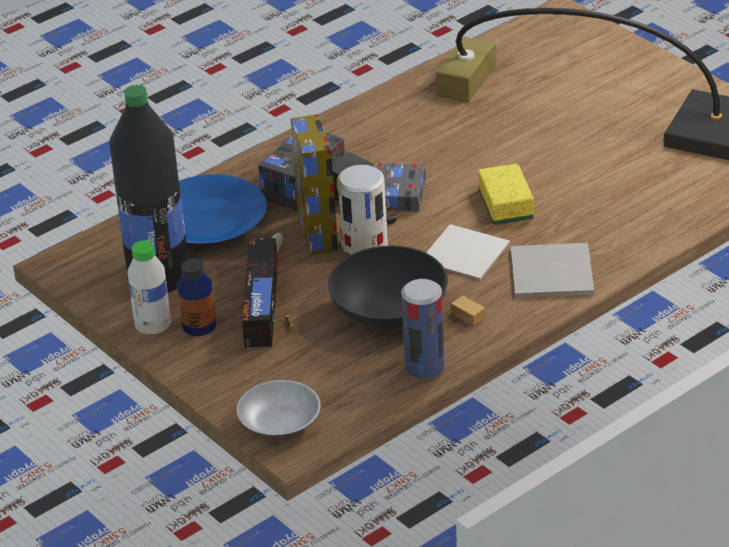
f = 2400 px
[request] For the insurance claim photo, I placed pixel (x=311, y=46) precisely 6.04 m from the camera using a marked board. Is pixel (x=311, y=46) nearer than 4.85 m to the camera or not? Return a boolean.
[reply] False
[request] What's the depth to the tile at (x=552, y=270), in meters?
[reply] 3.69
